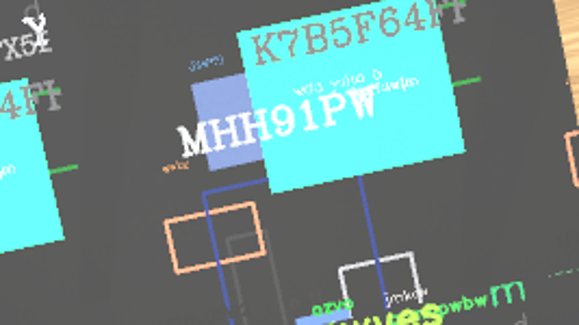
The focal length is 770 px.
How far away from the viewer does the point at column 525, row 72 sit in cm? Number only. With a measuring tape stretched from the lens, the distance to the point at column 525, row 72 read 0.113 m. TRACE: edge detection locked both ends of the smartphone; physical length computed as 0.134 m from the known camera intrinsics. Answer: 11.3
